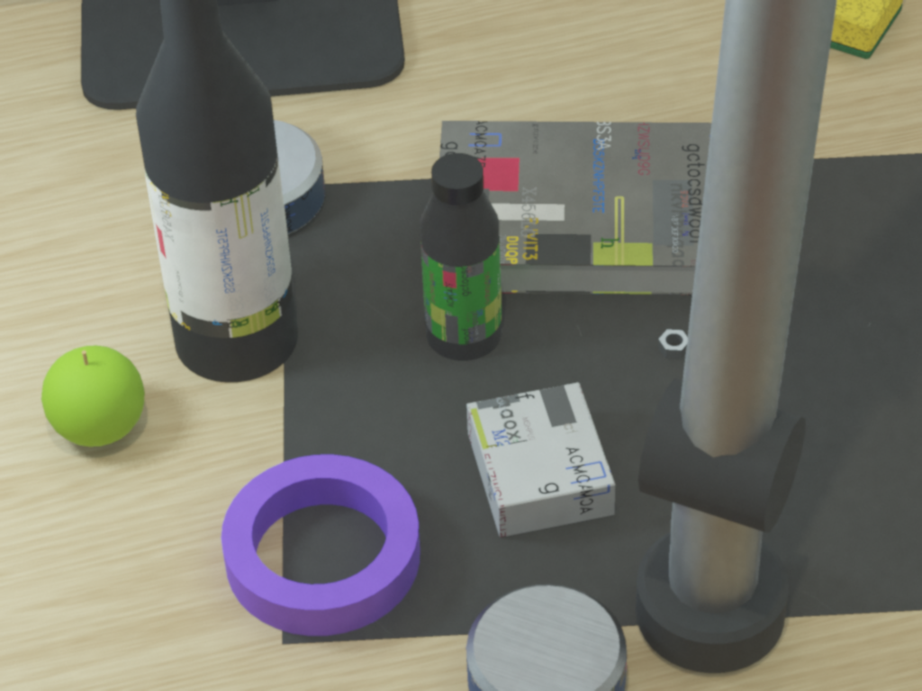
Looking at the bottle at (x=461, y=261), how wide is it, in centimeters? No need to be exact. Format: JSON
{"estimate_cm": 5}
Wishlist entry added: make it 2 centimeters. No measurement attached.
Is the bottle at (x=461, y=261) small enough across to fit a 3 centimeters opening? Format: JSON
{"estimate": false}
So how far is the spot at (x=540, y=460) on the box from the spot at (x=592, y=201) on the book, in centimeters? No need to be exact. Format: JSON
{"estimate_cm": 22}
